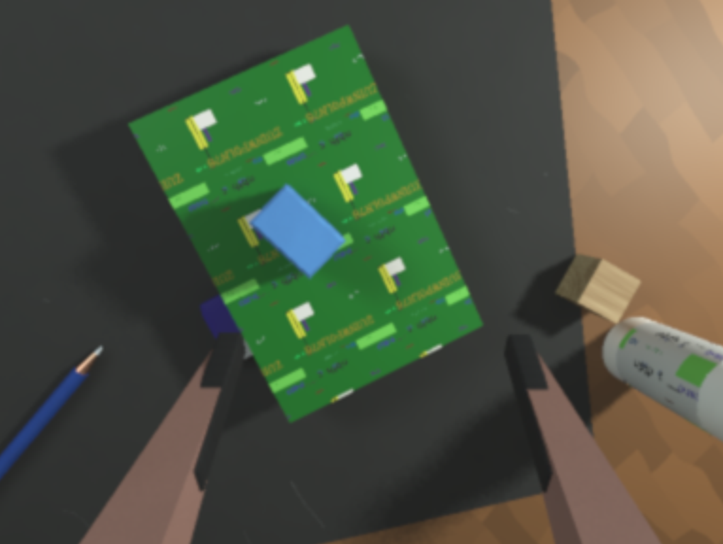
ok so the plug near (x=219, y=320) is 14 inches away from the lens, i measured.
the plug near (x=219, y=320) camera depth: 14 inches.
